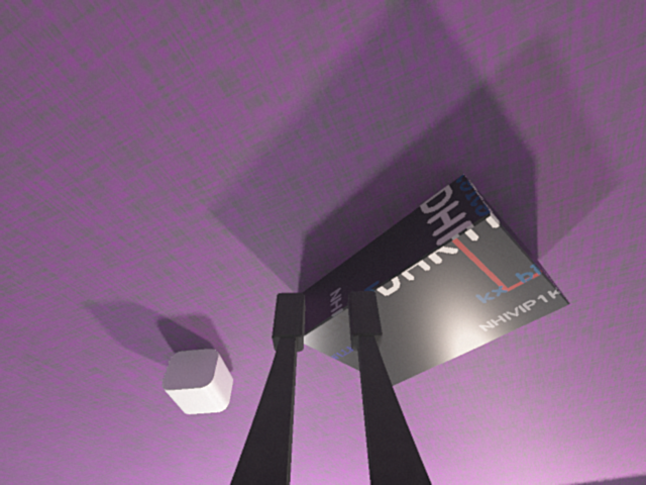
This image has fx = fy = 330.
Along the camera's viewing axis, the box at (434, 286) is 137 millimetres out.
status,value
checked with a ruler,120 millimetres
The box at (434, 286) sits 120 millimetres from the camera.
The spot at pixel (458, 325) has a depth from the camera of 136 millimetres.
